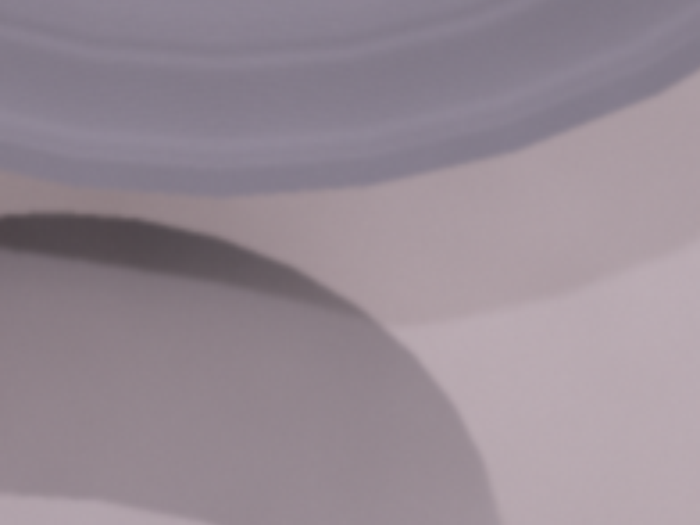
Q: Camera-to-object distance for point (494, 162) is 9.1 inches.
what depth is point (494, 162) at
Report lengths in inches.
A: 9.1 inches
